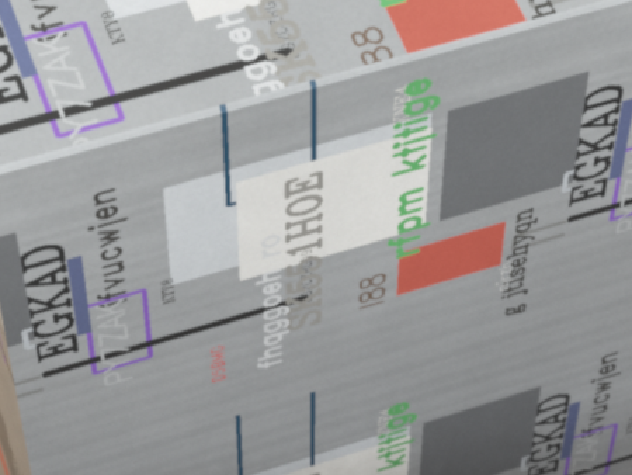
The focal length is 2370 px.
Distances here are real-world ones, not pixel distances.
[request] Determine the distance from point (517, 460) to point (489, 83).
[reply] Roughly 11.4 centimetres.
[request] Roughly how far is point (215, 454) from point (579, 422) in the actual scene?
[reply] Just about 7.4 centimetres.
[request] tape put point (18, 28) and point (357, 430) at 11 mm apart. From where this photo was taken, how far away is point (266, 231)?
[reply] The depth is 34.8 centimetres.
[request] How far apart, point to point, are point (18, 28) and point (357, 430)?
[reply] It looks closer to 10.8 centimetres, so I'd double-check that 11 mm.
